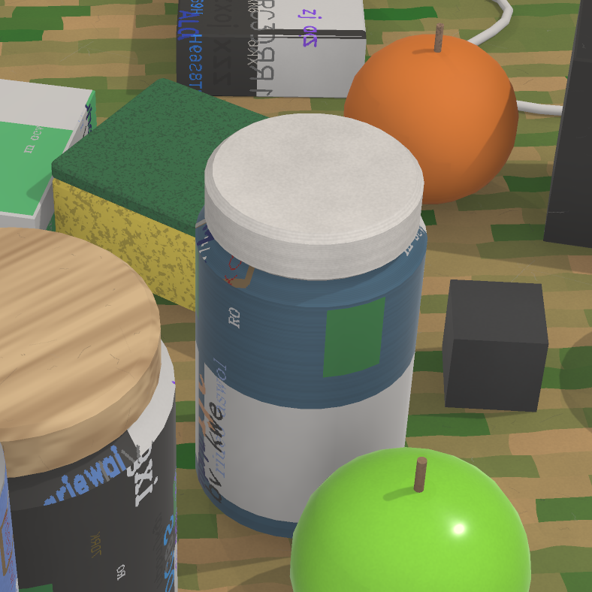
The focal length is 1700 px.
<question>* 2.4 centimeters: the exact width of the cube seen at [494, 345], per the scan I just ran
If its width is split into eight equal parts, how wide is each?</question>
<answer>0.3 centimeters.</answer>
